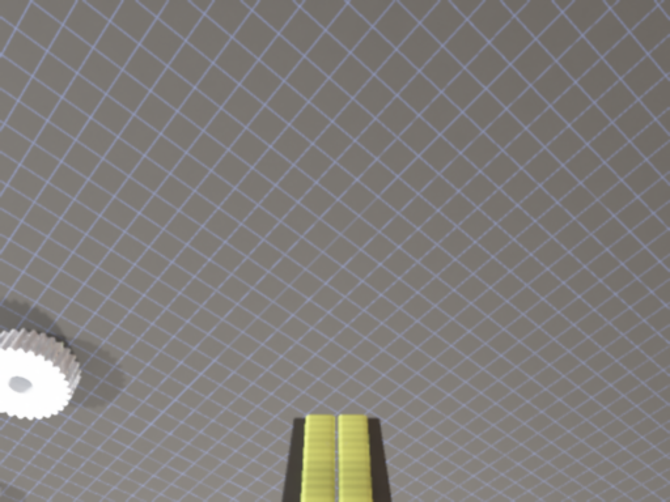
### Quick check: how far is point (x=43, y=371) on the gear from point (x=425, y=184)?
18.2 cm

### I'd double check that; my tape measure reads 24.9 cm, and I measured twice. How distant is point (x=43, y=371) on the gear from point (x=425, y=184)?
24.9 cm

